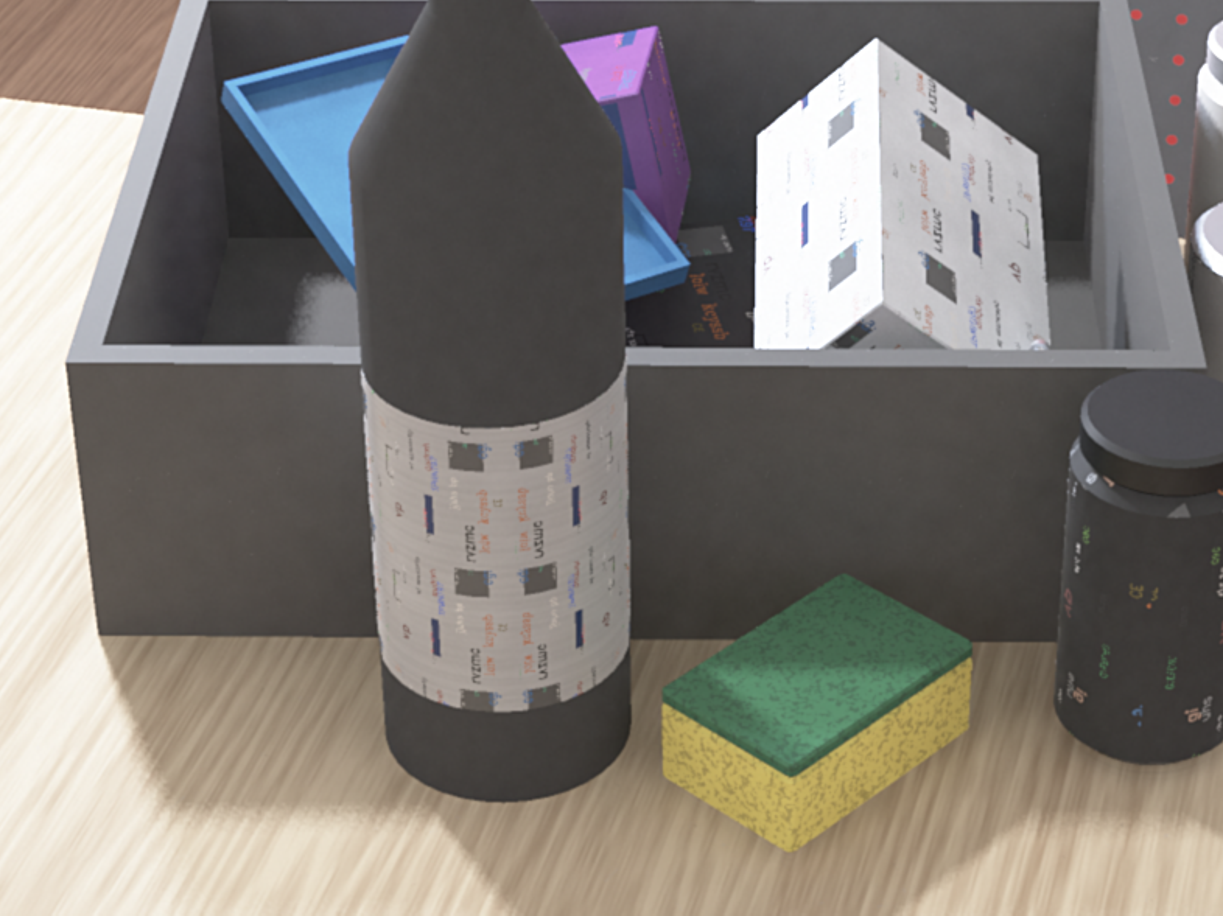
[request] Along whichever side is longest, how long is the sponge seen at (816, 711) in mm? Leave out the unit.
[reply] 105
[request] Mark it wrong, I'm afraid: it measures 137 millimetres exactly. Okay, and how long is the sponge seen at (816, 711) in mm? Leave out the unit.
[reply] 137
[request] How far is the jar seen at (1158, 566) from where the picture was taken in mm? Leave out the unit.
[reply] 1467
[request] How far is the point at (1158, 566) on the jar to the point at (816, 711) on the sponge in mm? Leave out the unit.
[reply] 164
